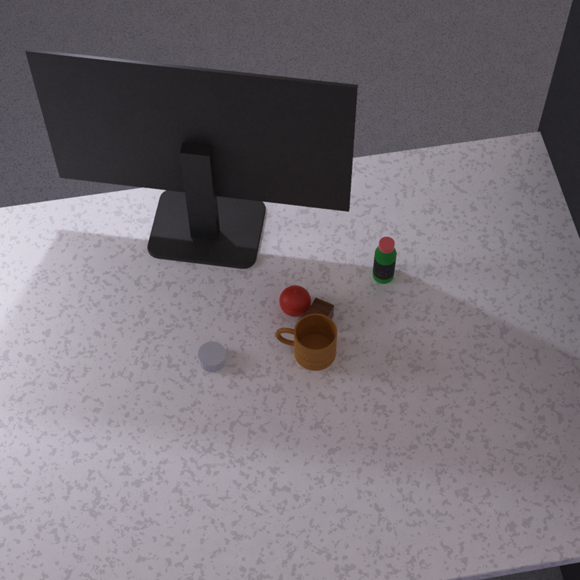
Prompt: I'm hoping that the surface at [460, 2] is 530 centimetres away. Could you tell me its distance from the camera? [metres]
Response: 3.9 metres

